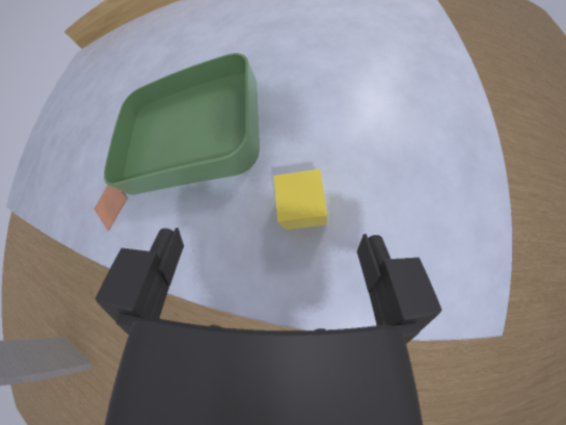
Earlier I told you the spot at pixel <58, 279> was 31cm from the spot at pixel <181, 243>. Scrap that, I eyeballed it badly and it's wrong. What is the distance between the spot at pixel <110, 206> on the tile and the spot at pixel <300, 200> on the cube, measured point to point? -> ~27cm
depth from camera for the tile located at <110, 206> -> ~28cm
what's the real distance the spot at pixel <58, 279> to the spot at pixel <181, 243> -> ~247cm
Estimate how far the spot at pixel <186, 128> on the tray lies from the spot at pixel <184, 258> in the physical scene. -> ~17cm
